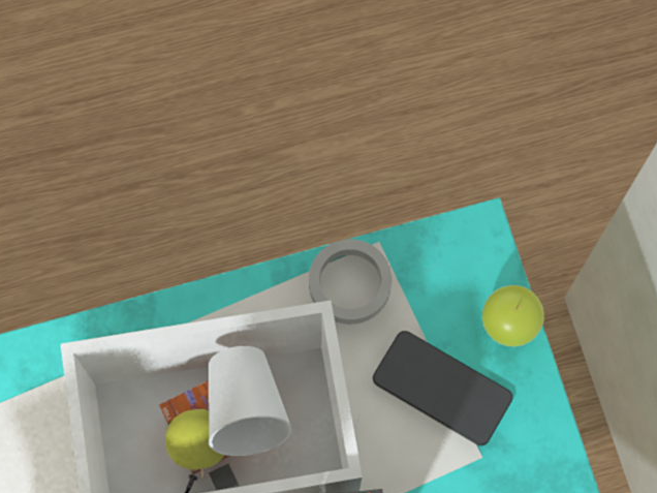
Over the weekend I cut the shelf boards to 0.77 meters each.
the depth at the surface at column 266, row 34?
2.72 meters
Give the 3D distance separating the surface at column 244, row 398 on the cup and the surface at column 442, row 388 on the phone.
0.3 meters
